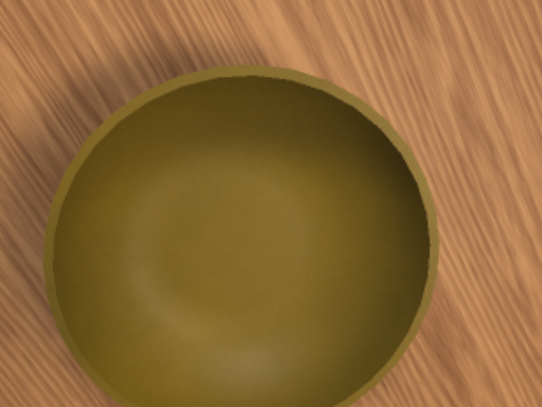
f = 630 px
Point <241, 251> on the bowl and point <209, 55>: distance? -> Roughly 69 millimeters.
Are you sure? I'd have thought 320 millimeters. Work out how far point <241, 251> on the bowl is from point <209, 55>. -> Roughly 69 millimeters.
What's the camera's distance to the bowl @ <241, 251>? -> Roughly 230 millimeters.
